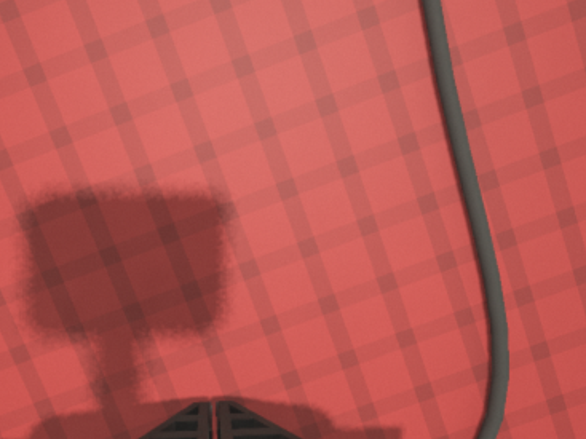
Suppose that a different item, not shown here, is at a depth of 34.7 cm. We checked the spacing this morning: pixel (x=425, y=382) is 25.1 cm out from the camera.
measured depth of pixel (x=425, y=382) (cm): 25.1
